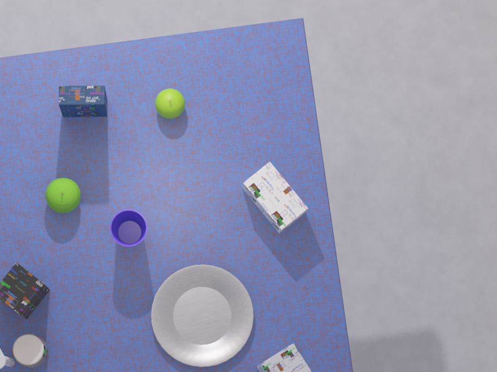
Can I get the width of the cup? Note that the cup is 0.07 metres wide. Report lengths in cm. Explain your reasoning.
Actual span = 7.0 cm (given)
There's nothing to calculate: the width is 7.0 cm.
